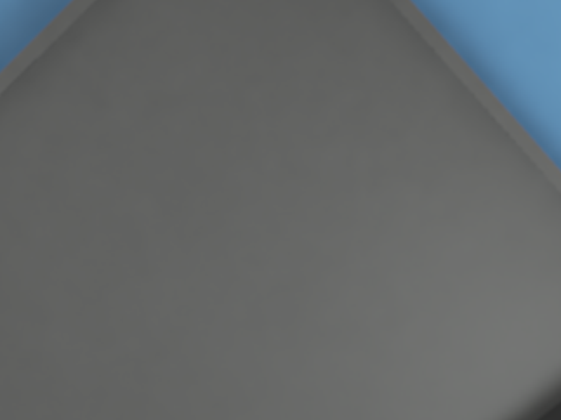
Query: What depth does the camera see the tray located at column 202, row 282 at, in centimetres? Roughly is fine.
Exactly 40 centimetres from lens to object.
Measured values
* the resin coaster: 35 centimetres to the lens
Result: 40 centimetres
